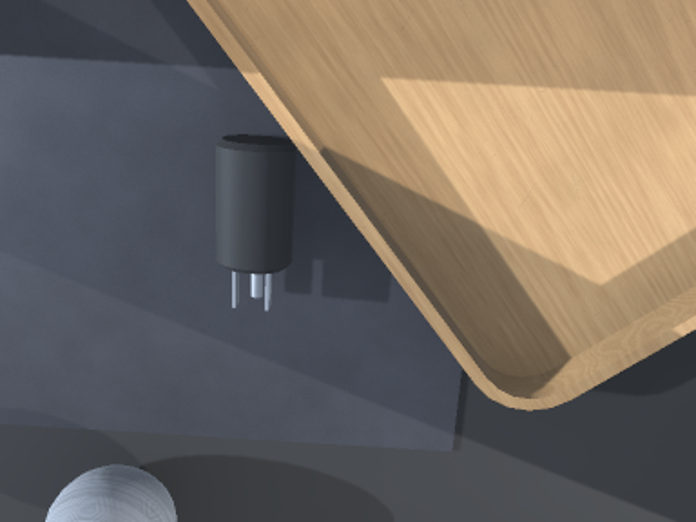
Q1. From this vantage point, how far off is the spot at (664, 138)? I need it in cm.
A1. About 24.1 cm.

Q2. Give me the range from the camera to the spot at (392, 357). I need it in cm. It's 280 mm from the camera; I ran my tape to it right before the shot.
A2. 28 cm.

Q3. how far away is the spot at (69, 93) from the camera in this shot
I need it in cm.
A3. About 25.3 cm.

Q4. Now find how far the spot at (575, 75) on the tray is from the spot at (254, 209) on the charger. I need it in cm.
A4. About 12.6 cm.

